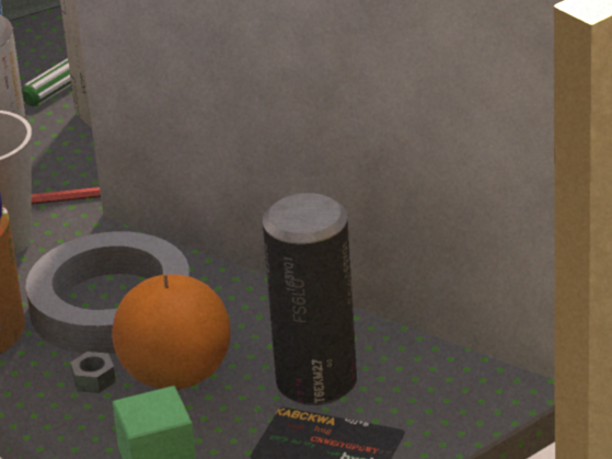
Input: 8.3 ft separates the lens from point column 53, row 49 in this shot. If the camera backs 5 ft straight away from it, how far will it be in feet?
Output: 13.3 ft
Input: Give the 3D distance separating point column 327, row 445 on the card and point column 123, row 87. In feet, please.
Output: 1.4 ft
